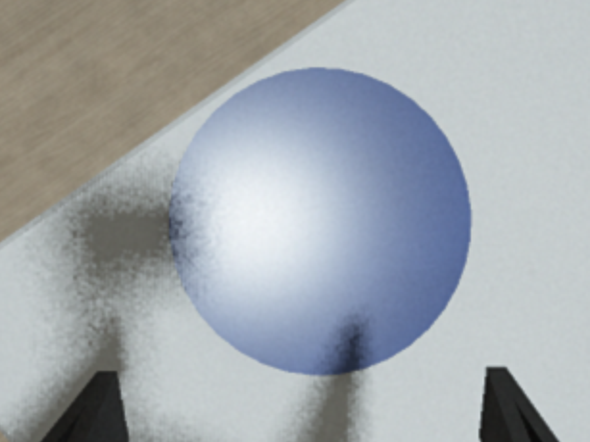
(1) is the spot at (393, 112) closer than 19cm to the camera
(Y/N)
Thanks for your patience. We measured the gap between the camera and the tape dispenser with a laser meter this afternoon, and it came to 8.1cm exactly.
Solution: N.
